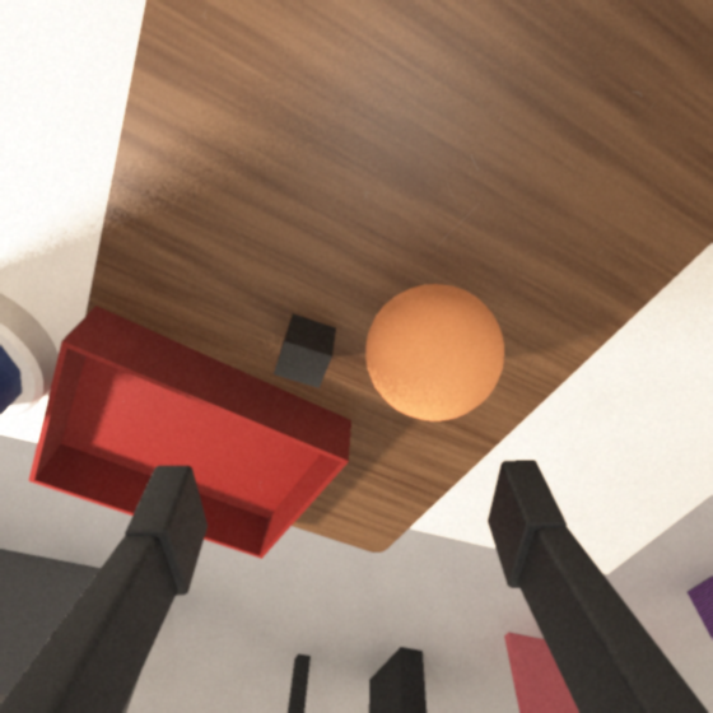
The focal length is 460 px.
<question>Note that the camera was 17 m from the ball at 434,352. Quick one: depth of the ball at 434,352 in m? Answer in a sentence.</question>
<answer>That 17 m doesn't fit this picture. I'd estimate 0.194 m.</answer>
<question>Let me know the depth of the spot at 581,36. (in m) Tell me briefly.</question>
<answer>Maybe 0.176 m.</answer>
